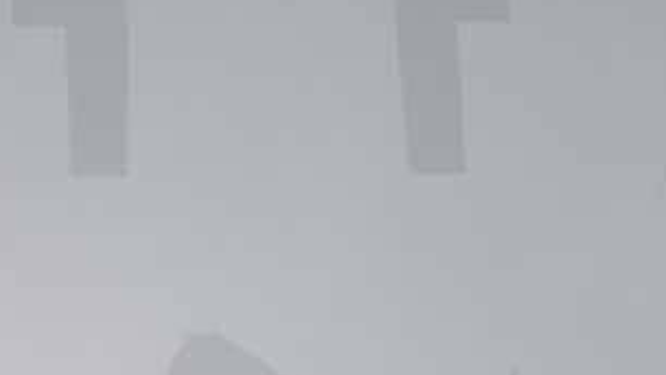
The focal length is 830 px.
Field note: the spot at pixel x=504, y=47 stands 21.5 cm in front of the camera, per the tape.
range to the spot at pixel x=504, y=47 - 21.5 cm.
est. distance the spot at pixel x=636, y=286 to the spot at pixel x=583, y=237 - 1.5 cm.
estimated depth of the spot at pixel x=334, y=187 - 19.6 cm.
